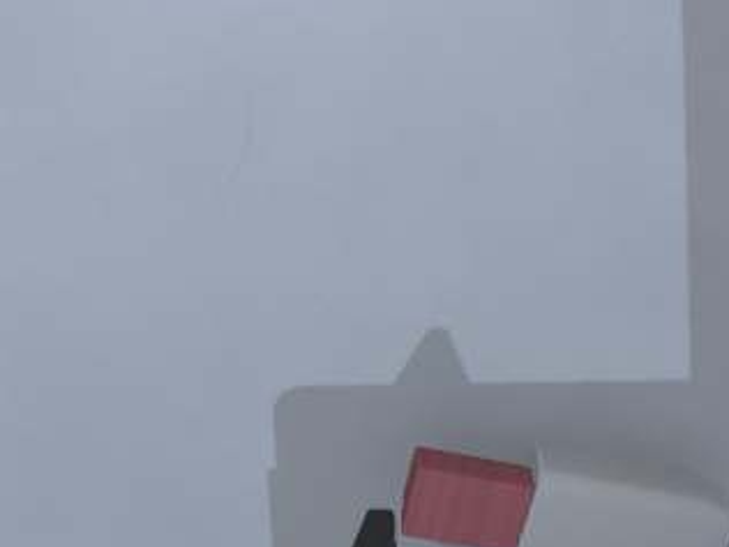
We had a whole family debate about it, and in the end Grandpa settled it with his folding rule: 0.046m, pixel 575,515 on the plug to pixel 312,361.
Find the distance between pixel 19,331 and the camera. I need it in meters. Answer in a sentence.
The distance from the camera to pixel 19,331 is 0.192m.

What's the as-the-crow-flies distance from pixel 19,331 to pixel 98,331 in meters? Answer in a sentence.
As the crow flies, pixel 19,331 to pixel 98,331 is 0.011m.

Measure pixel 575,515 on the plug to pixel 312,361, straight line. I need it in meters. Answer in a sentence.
The segment joining pixel 575,515 on the plug and pixel 312,361 has a length of 0.046m.

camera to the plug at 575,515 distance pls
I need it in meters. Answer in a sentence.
The camera sees the plug at 575,515 at a depth of 0.188m.

